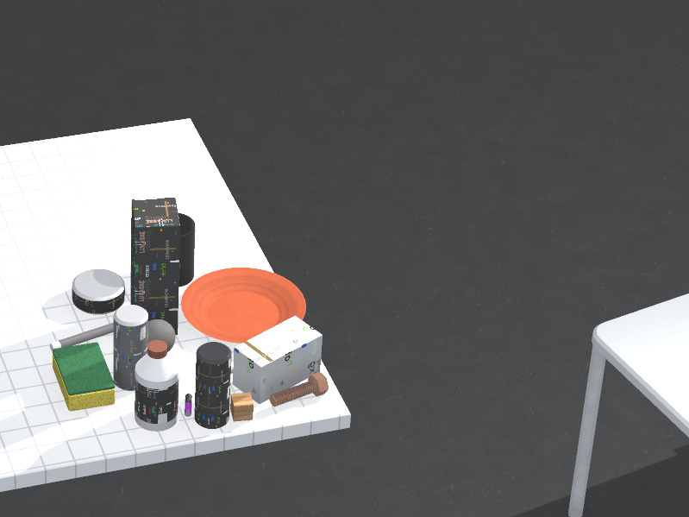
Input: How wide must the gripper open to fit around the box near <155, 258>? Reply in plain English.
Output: For the box near <155, 258>, the width is 0.07 meters.
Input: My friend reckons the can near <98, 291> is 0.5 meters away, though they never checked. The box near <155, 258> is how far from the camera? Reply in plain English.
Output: In camera coordinates, the box near <155, 258> has a depth of 4.06 meters.
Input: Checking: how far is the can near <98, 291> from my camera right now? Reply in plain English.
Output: In camera coordinates, the can near <98, 291> has a depth of 4.18 meters.
